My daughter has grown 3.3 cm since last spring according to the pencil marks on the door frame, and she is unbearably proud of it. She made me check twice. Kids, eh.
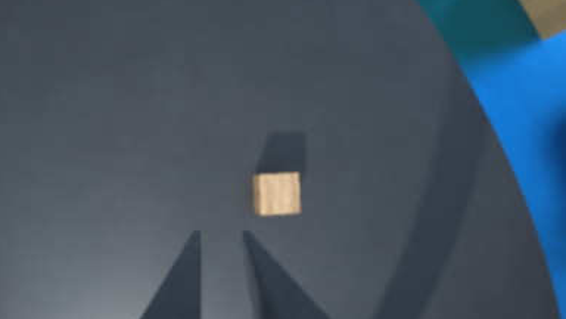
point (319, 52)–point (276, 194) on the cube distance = 15.2 cm.
